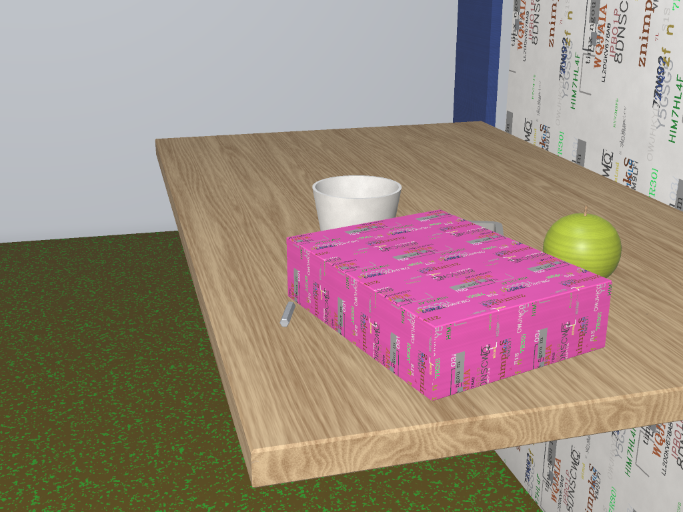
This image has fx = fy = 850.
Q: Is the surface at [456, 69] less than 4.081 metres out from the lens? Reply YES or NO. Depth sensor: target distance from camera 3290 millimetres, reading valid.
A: YES
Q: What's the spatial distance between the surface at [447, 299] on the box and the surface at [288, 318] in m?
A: about 0.192 metres
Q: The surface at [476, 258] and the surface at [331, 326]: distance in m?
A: about 0.164 metres
